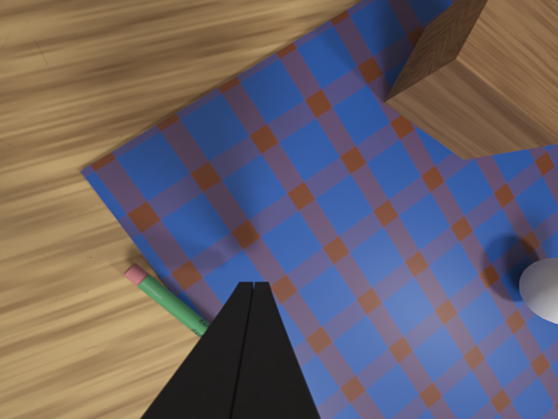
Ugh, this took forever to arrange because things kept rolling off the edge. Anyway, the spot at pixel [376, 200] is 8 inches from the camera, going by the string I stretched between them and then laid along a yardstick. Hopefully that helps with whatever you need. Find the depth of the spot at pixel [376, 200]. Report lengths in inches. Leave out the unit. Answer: 8
